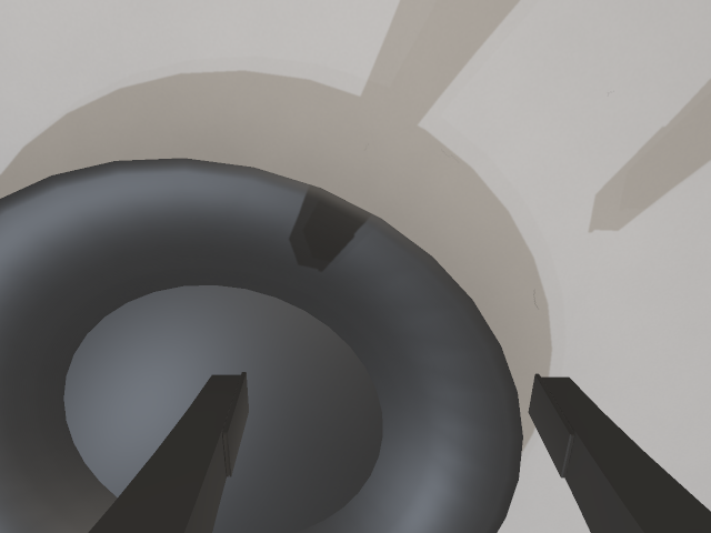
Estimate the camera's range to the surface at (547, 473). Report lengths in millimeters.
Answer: Roughly 165 mm
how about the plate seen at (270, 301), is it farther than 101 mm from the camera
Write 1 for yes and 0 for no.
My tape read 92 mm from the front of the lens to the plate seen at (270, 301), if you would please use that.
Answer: 0
